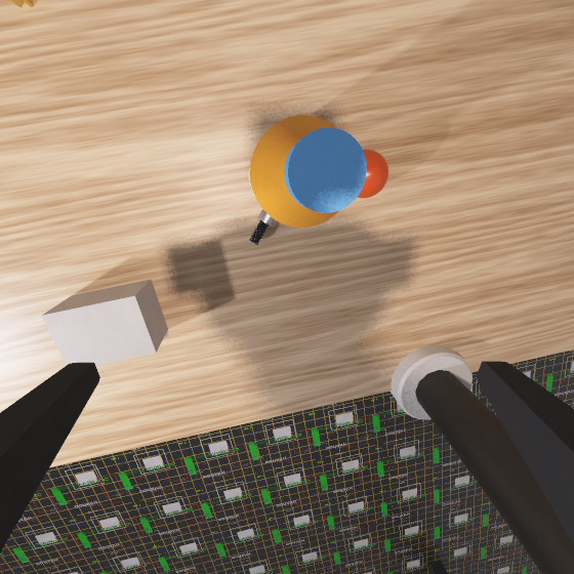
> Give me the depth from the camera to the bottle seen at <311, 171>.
about 11.7 centimeters
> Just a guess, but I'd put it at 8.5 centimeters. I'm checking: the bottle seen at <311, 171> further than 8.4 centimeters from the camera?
yes
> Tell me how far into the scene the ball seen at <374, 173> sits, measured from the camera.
about 25.5 centimeters
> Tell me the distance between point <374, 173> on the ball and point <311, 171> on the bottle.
about 15.8 centimeters
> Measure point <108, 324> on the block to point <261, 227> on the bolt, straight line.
about 15.3 centimeters
